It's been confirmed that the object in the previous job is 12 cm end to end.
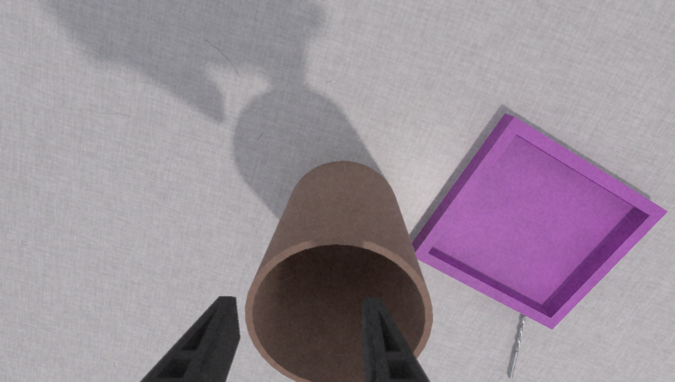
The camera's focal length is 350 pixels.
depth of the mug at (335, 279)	23 cm
